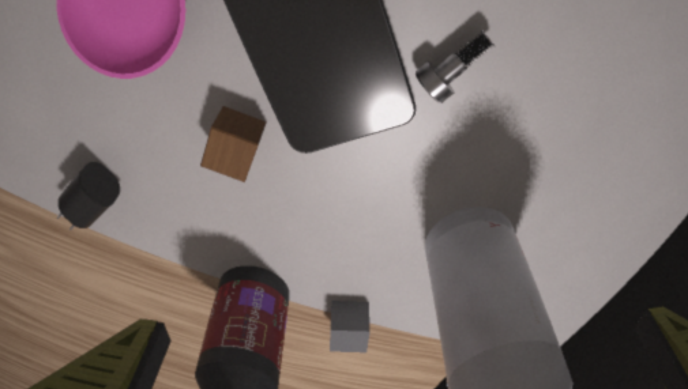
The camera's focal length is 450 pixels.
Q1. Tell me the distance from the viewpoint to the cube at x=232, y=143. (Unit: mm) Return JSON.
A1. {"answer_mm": 240}

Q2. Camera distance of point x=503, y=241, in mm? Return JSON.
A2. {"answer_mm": 272}

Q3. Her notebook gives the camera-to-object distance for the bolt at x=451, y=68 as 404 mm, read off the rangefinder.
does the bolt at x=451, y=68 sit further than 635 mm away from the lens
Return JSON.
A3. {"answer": false}

